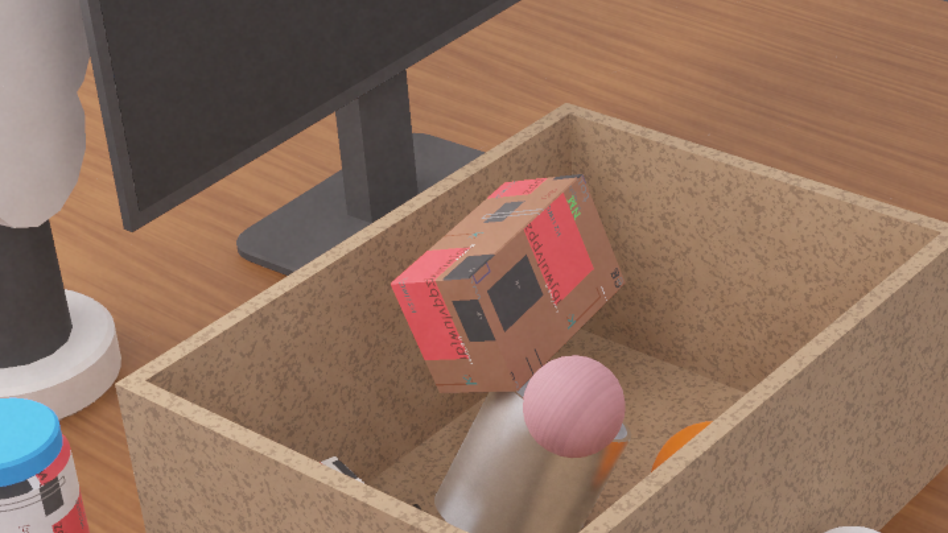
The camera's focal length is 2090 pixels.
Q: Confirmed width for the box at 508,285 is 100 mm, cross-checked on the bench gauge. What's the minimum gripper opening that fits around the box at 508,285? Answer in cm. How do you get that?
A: Real size = 10.0 cm (as stated)
There's nothing to calculate: the width is 10.0 cm.
